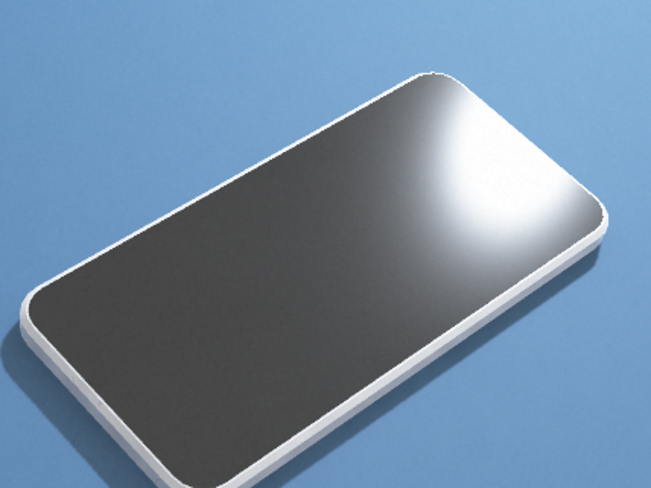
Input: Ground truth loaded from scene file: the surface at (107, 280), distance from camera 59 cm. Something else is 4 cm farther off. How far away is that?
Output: 63 cm
